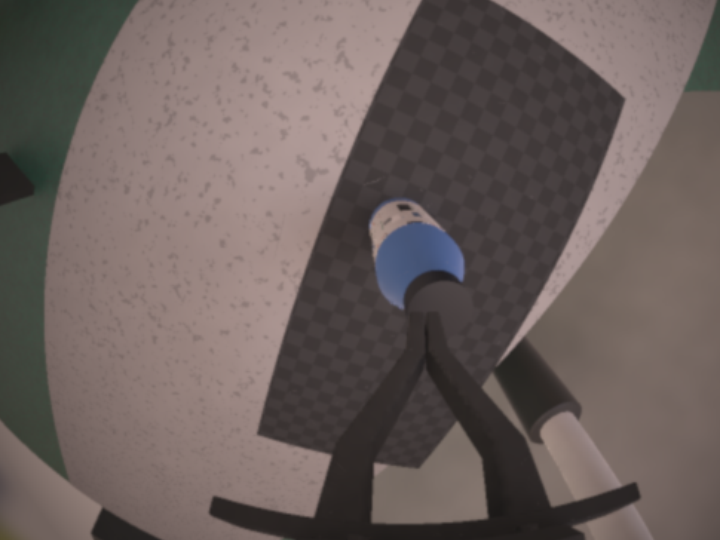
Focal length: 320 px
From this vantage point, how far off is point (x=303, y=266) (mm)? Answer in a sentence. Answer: The z-distance from the camera to point (x=303, y=266) is 291 mm.
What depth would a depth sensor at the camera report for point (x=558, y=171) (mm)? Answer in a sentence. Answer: The depth of point (x=558, y=171) is 257 mm.
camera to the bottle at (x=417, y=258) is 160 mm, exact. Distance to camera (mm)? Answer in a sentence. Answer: The distance between the lens and the bottle at (x=417, y=258) is 160 mm.
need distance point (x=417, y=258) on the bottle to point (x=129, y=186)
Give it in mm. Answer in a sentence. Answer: Measured point to point, point (x=417, y=258) on the bottle and point (x=129, y=186) are 295 mm apart.
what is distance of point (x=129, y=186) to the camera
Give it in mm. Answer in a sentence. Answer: The camera is separated from point (x=129, y=186) by 266 mm.
